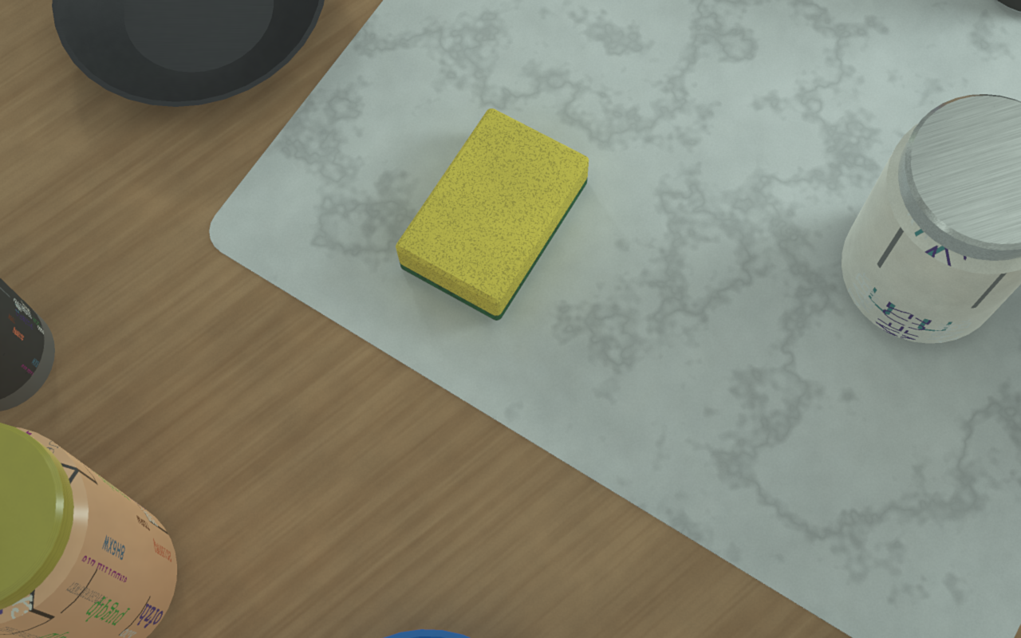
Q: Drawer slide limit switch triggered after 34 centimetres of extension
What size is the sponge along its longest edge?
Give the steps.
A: Distance: about 64.3 cm
Edges: (442, 290), (542, 134)
Span in the image = sqrt((542 - 442)^2 + (290 - 134)^2) = 185 px
Focal length: about 1280 px
Physical span = distance * span in the image / focal length = 64.3 * 185 / 1280 = 9.3 cm
